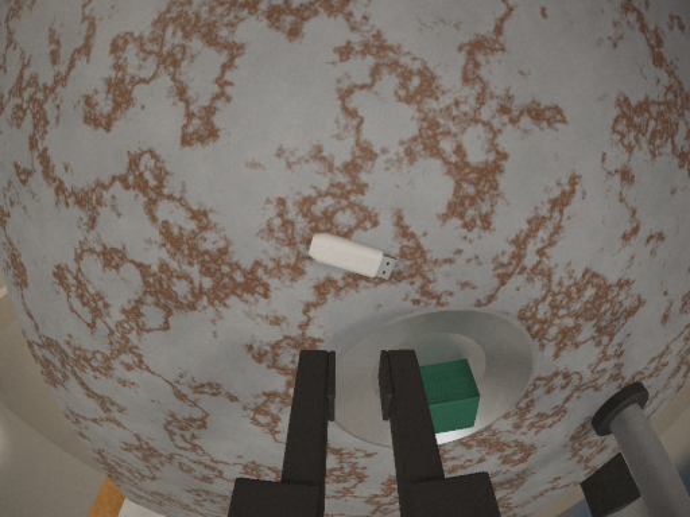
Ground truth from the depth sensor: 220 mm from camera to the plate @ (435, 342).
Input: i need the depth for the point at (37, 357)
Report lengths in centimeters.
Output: The z-distance from the camera to the point at (37, 357) is 28.7 cm.
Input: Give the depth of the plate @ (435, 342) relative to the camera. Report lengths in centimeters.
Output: The z-distance from the camera to the plate @ (435, 342) is 22 cm.
